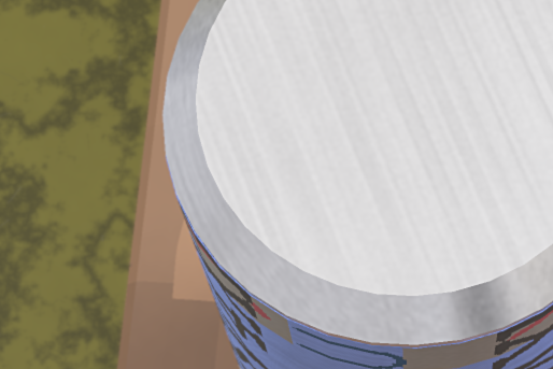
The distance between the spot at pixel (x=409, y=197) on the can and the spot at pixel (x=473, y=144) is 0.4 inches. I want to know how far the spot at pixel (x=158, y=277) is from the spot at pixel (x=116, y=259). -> ~34.5 inches
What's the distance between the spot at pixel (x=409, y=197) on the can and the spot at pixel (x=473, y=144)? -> 0.4 inches
